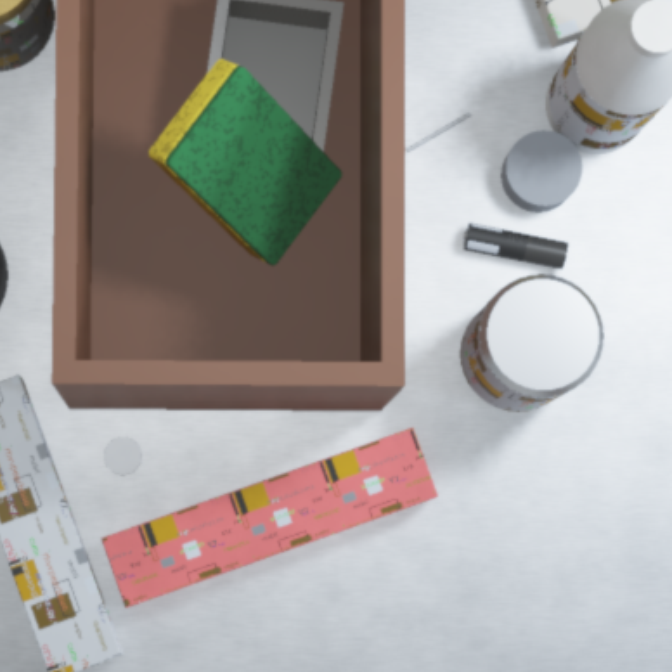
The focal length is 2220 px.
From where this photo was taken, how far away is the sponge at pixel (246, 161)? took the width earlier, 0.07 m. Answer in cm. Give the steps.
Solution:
Physical span = 7.0 cm (your figure)
Opposite edges: (203, 207), (290, 117)
Span in the image = √((290 − 203)² + (207 − 117)²) = 125 px
Distance from the camera = focal length × physical span ÷ span in the image = 2220 × 7.0 ÷ 125 = 124.3 cm
